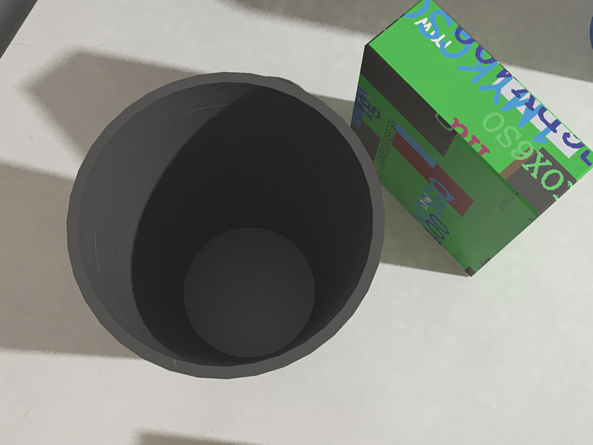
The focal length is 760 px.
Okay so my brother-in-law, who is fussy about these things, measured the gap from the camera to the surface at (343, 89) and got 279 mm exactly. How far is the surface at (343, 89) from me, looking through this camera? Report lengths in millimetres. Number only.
279
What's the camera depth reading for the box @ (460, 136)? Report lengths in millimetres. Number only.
194
